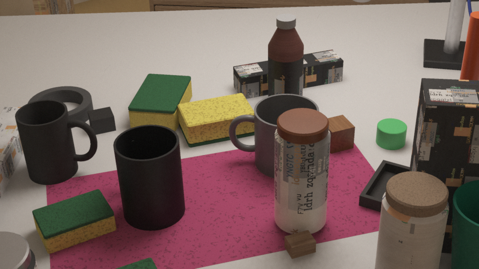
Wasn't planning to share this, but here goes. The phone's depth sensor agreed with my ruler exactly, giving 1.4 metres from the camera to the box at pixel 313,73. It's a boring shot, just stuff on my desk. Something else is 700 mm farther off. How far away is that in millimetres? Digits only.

2100

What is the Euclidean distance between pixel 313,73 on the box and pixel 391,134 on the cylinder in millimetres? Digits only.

261

